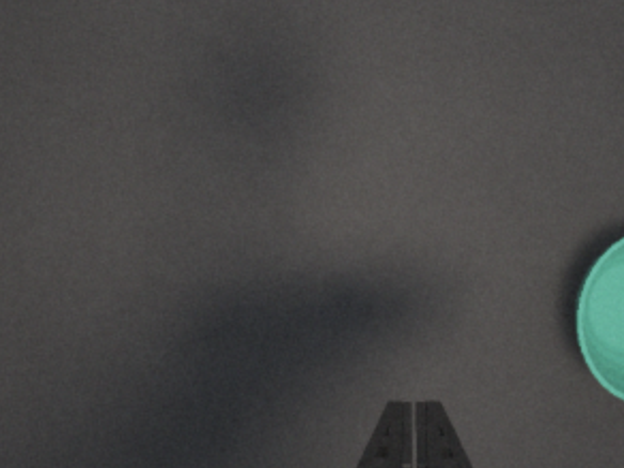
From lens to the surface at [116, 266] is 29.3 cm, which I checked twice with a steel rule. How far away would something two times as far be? 58.6 cm
